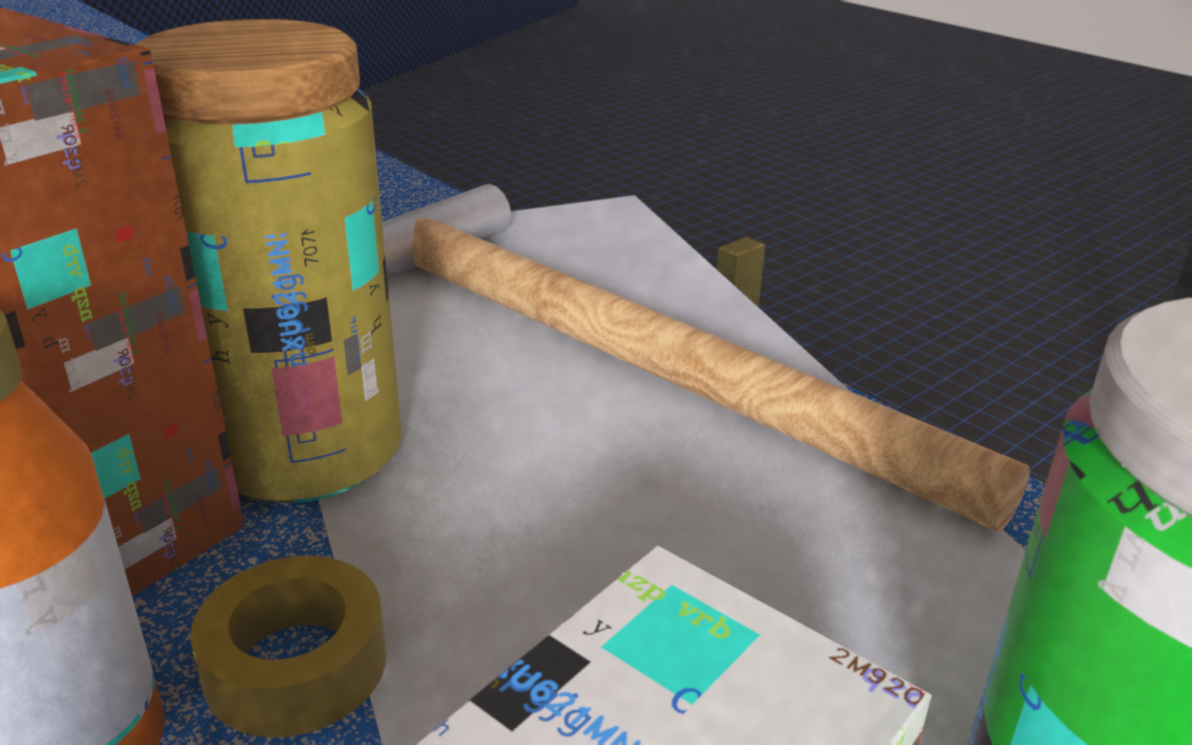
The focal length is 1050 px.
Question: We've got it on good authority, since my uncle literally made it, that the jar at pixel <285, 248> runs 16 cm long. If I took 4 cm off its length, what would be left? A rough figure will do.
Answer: It works out to 12 cm.

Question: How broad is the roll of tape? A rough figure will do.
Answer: 5 cm wide.

